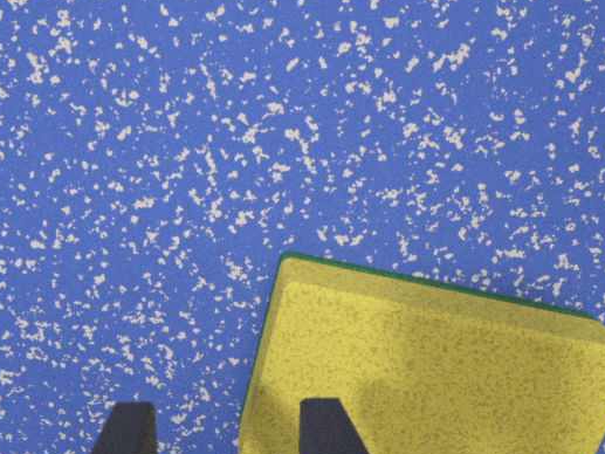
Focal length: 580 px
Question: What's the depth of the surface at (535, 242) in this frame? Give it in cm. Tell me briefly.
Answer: About 19.9 cm from the camera.

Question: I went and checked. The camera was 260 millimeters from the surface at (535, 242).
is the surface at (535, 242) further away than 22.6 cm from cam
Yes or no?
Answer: yes

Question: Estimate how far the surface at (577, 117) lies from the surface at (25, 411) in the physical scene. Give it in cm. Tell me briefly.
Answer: Straight line: 27.6 cm.

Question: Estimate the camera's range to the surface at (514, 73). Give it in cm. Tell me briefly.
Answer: The depth is 23.7 cm.

